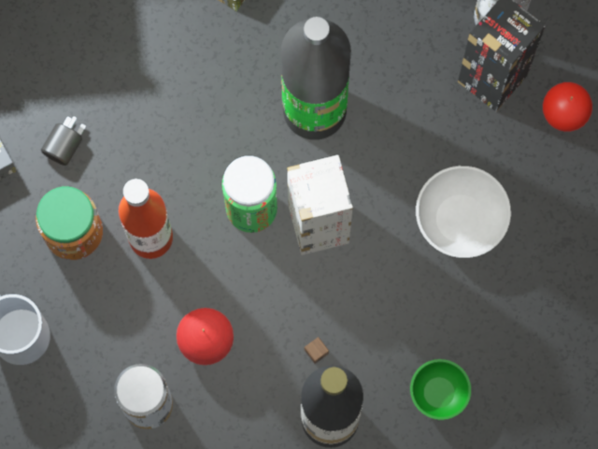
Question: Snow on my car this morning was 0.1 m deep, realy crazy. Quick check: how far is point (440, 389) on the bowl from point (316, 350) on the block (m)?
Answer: 0.17 m.

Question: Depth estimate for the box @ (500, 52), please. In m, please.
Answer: 2.34 m.

